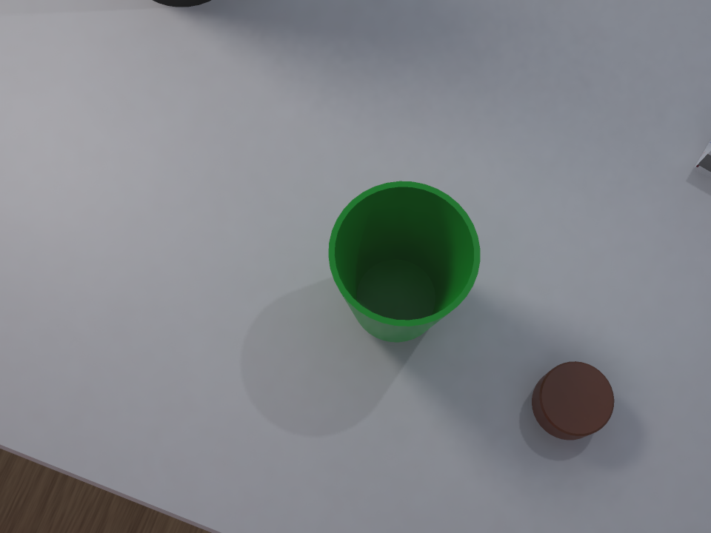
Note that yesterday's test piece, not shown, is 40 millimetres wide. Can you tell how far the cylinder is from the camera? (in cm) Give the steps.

Physical size ≈ 4.3 cm
Endpoints: (539, 423), (606, 379)
Size in pixels = √((606 − 539)² + (423 − 379)²) = 80 px
Focal length ≈ 900 px
Depth = focal length × physical size ÷ size in pixels = 900 × 4.3 ÷ 80 = 48.4 cm
